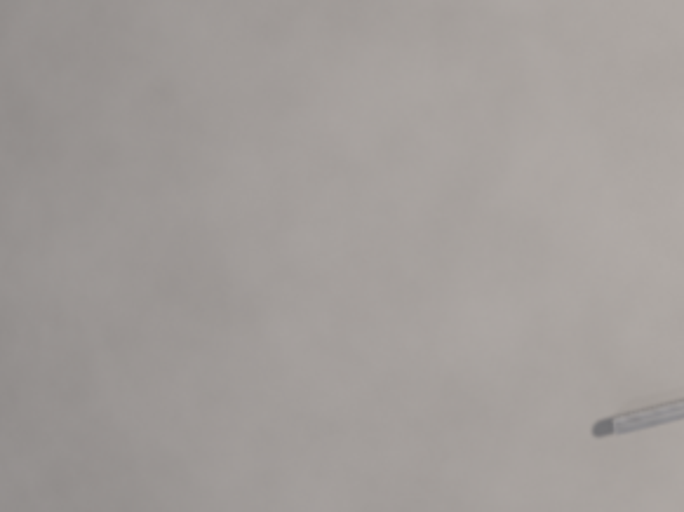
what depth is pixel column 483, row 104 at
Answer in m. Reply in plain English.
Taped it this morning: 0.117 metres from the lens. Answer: Pixel column 483, row 104 sits 0.117 metres from the camera.
